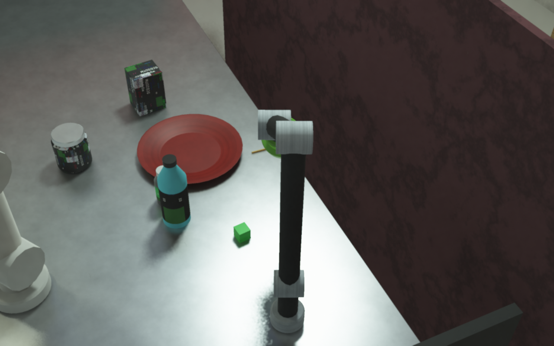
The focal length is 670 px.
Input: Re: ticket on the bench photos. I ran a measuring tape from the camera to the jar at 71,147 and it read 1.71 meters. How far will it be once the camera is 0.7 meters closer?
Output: 1.01 meters
